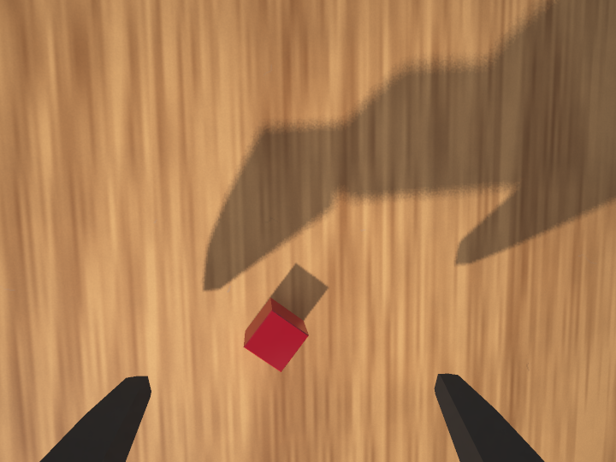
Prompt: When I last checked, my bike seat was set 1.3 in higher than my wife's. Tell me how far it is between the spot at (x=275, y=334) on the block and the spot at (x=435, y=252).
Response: 3.5 in.

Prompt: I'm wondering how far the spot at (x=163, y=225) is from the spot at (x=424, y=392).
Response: 6 in.

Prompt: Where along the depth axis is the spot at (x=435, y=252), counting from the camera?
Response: 7 in.

